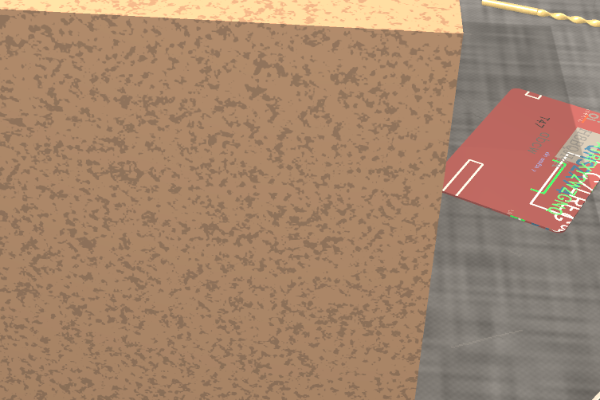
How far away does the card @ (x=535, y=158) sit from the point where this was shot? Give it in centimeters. 45.9
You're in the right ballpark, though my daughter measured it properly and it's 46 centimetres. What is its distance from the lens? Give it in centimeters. 46
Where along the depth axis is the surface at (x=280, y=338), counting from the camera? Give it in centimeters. 22.3
